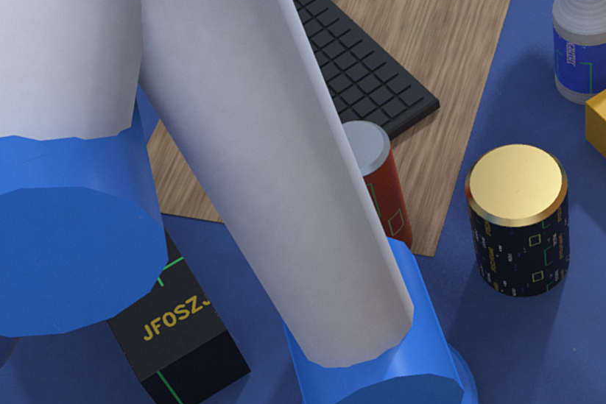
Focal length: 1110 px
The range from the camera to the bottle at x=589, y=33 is 35 in.
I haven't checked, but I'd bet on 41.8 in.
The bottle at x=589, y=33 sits 35 in from the camera.
